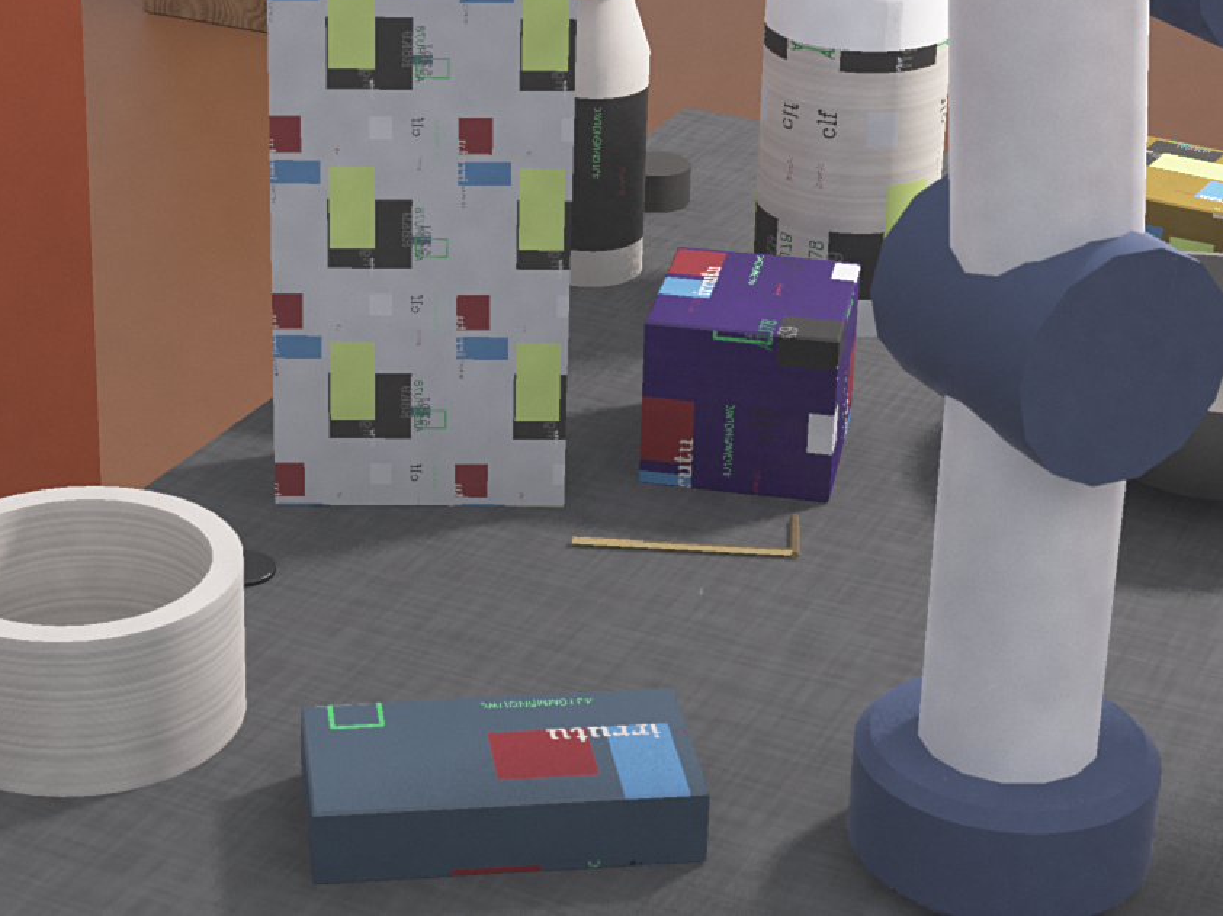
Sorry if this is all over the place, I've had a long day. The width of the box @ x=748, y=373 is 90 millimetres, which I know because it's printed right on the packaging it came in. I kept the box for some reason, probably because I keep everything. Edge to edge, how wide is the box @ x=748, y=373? 90 millimetres.
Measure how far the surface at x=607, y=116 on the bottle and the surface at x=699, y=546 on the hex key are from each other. 296 millimetres.
